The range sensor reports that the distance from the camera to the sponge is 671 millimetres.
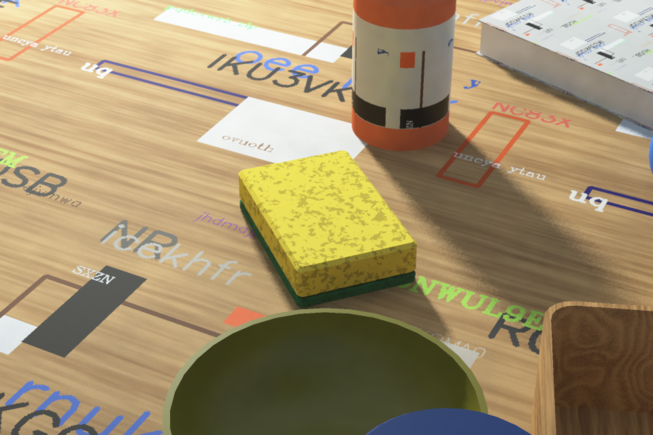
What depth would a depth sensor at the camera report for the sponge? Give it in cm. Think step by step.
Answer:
Distance from the camera ≈ 67.1 cm (from the question)
So the depth is 67.1 cm.
